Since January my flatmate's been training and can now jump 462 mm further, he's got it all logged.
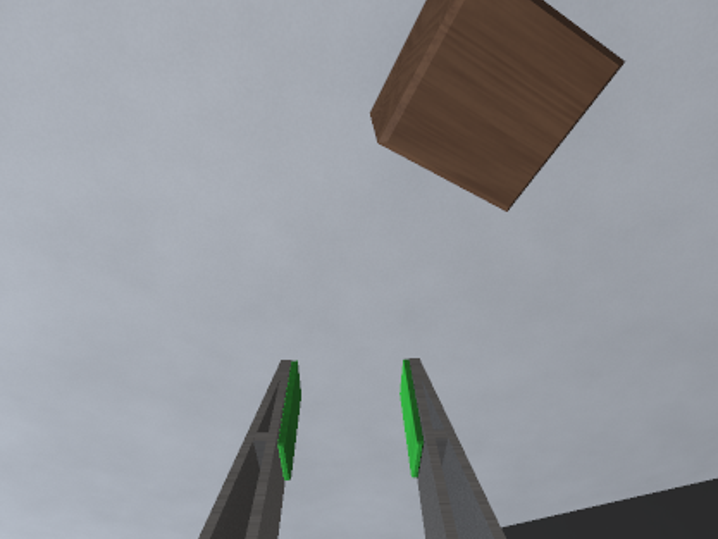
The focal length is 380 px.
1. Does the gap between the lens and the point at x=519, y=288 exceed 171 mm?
no
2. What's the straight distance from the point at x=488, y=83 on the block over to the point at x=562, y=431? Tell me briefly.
Estimated: 174 mm.
